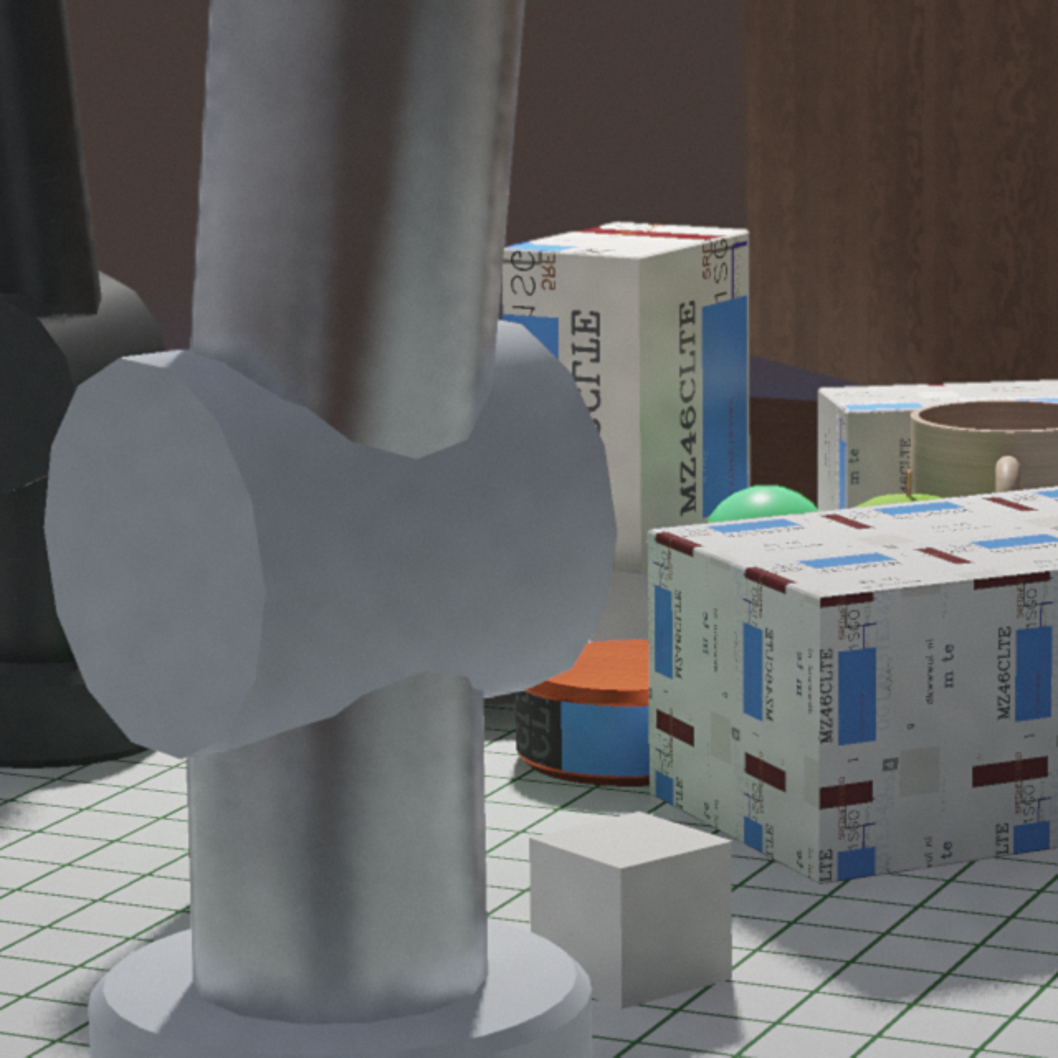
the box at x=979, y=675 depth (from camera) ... 124 cm
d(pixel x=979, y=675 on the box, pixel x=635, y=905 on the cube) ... 19 cm
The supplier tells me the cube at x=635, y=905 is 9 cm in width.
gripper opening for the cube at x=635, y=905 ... 9 cm
